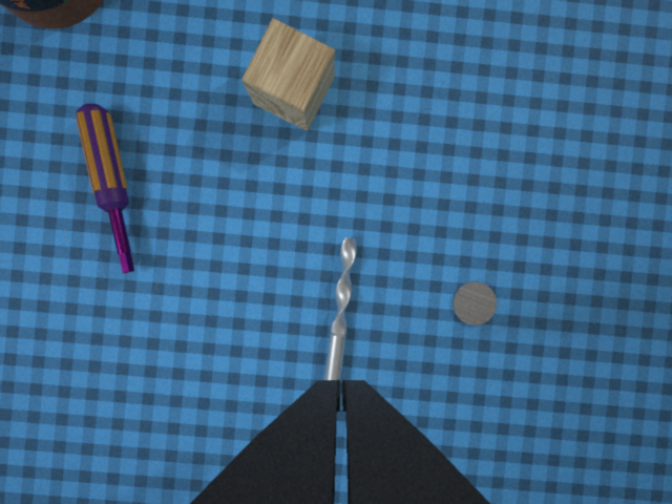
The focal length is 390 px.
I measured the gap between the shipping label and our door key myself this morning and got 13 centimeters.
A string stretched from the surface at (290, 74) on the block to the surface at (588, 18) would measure 17 centimeters.
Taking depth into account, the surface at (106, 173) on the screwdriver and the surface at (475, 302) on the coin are 20 centimeters apart.
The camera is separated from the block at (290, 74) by 17 centimeters.
